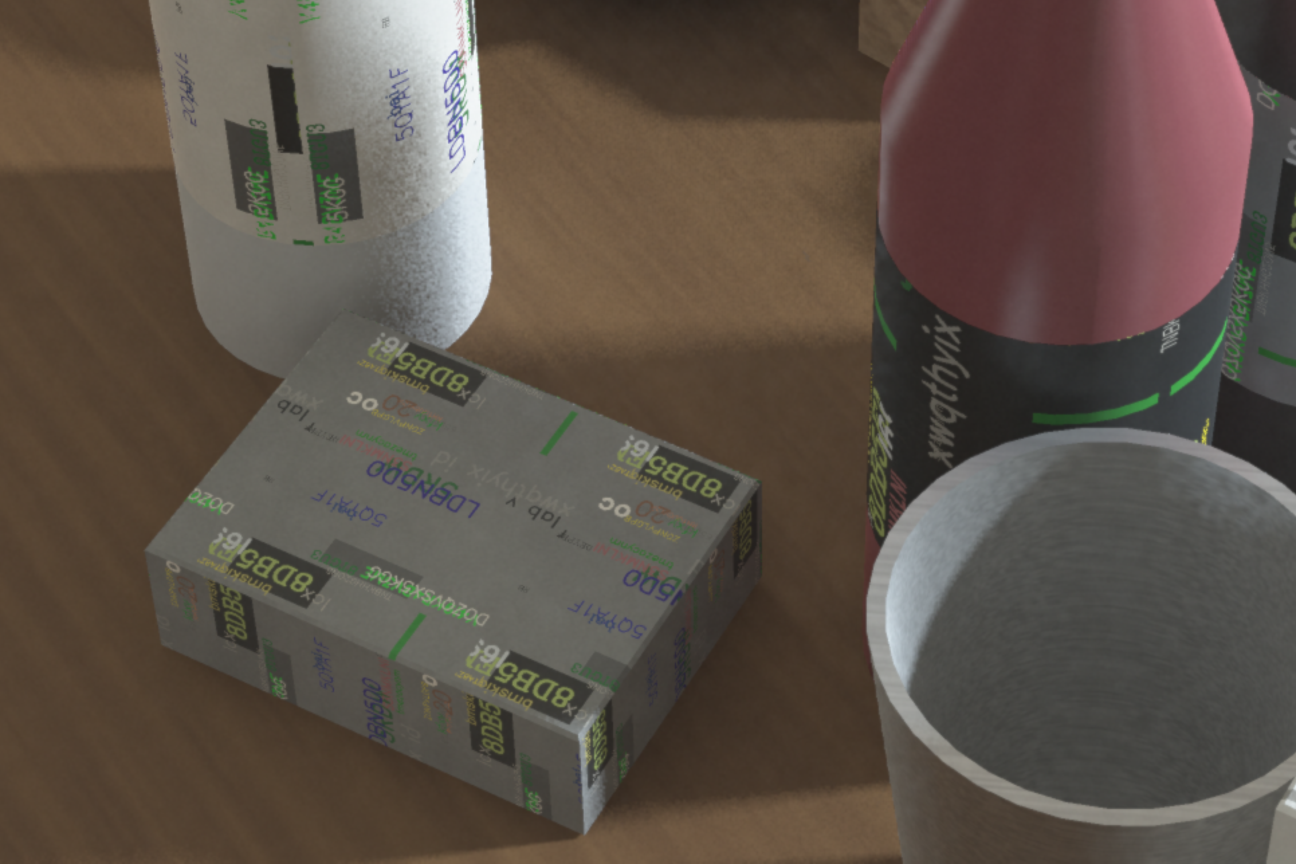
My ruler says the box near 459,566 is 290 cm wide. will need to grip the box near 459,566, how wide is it It looks closer to 9.5 cm, so I'd double-check that 290 cm.
